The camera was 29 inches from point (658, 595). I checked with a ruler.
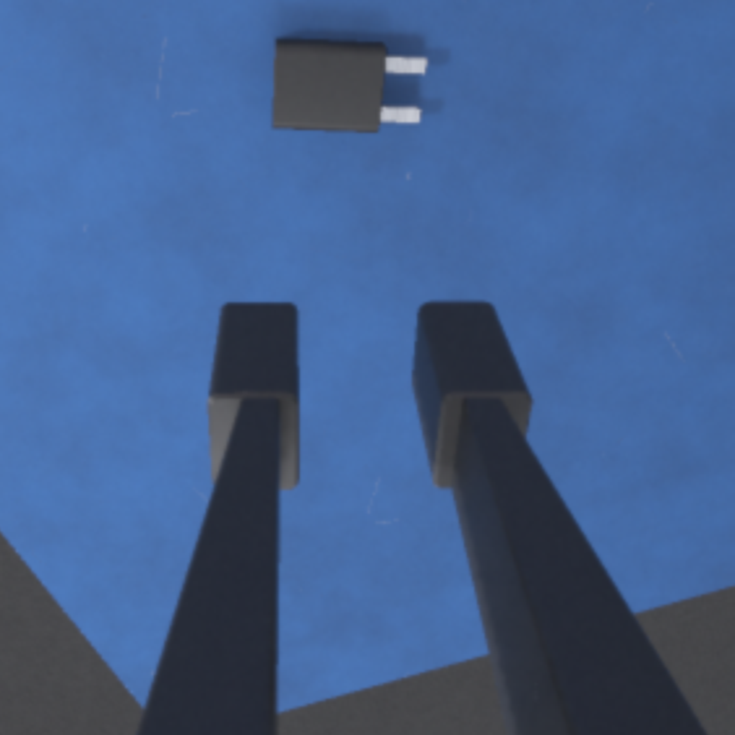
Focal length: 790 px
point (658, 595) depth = 29 inches
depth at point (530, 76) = 17.9 inches
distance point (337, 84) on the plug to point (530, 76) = 4.6 inches
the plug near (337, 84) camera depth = 16.8 inches
